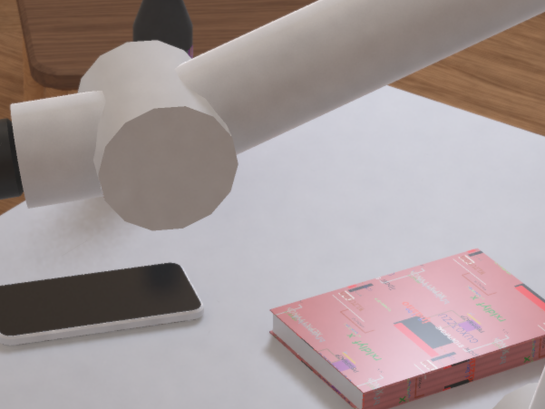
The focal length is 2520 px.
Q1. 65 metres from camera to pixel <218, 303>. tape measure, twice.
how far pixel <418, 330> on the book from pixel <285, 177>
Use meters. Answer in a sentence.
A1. They're about 0.27 metres apart.

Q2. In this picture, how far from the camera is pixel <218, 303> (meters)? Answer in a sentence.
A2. It looks closer to 1.84 metres, so I'd double-check that 65 metres.

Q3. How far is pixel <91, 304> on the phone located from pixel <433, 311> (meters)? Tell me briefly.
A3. roughly 0.25 metres

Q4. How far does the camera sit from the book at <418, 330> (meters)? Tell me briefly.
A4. 1.78 metres, roughly.

